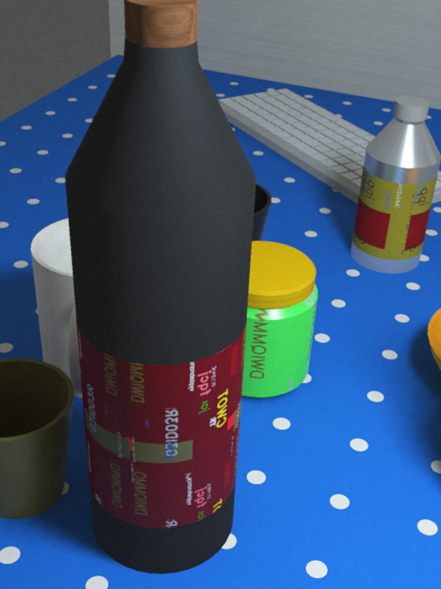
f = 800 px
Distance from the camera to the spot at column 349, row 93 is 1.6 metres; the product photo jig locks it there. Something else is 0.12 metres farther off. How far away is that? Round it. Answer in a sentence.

That would be 1.72 metres.

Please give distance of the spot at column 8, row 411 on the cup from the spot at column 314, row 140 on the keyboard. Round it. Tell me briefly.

Straight line: 0.8 metres.

